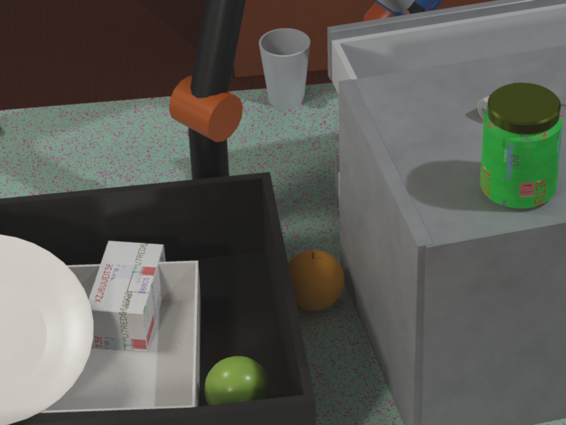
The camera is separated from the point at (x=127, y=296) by 2.07 m.
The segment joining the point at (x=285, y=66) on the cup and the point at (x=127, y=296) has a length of 0.49 m.
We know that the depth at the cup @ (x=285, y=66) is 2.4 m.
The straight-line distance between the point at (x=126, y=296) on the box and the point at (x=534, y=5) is 0.61 m.
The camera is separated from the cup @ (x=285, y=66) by 2.4 m.
